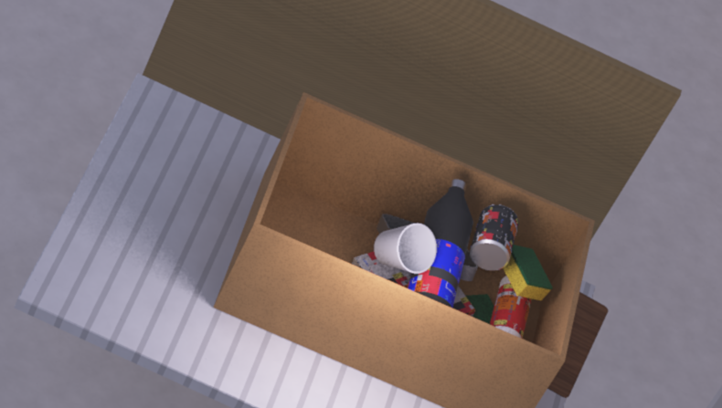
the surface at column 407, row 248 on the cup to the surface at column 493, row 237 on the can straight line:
0.5 ft
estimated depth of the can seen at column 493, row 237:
15.4 ft
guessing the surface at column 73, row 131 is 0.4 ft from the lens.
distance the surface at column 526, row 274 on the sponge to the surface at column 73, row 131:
5.4 ft
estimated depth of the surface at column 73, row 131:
19.8 ft
